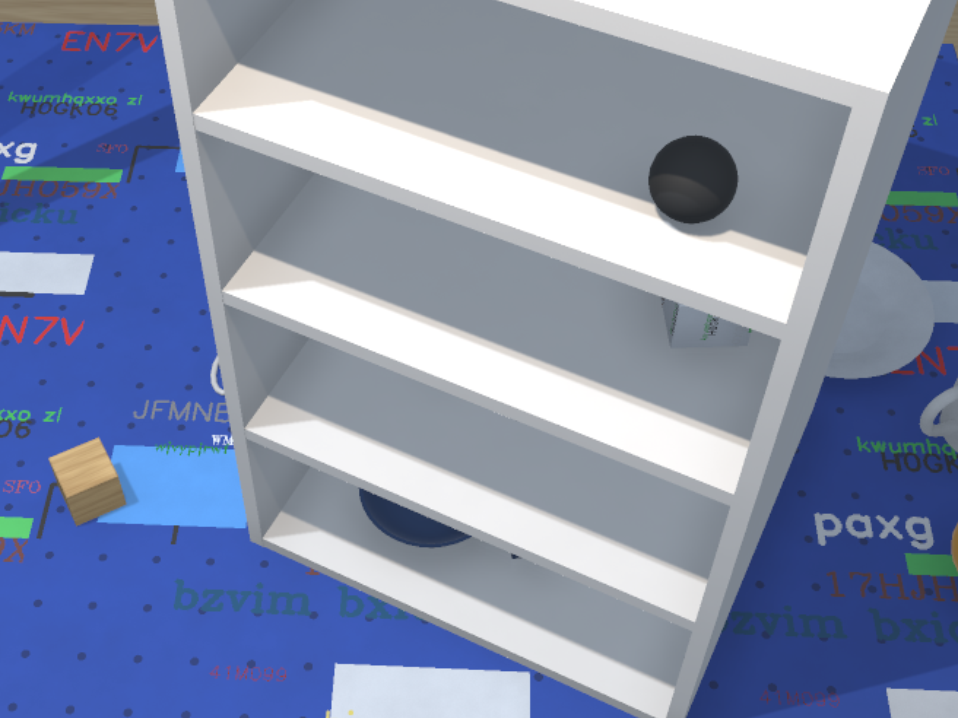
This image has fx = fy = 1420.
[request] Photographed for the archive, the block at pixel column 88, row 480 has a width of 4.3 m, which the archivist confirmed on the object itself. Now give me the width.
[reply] About 4.3 centimetres, going by the photo. Is 4.3 m a typo?
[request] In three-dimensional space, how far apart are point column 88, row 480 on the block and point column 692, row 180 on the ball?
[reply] 59.6 centimetres
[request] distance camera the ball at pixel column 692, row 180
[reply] 67.2 centimetres
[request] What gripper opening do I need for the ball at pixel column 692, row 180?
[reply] 4.1 centimetres
